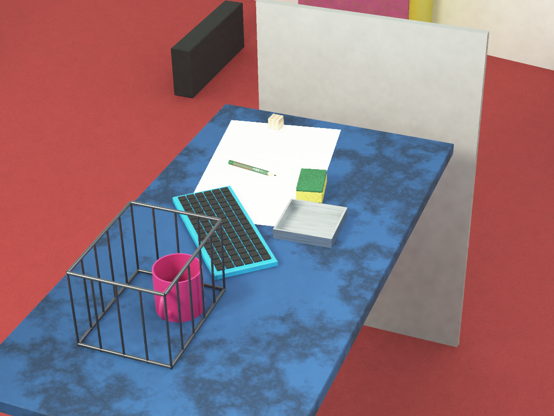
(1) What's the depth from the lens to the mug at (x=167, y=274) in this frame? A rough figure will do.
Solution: About 2 m from the camera.
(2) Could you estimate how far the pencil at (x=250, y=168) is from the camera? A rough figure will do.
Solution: That's 2.4 m.
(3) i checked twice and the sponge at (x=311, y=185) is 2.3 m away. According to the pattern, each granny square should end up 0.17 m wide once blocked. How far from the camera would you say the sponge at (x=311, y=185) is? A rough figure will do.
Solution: Depth: 2.3 m.
